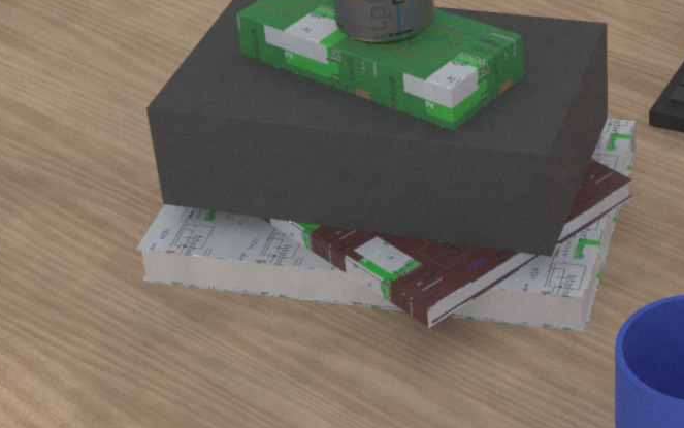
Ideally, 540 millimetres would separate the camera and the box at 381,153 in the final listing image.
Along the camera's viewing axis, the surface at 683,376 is 803 millimetres out.
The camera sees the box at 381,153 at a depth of 899 millimetres.
